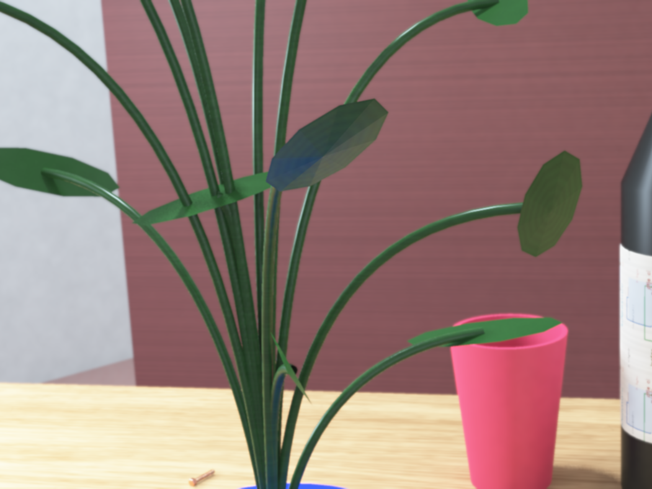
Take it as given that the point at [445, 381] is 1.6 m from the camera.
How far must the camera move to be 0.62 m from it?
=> 0.98 m
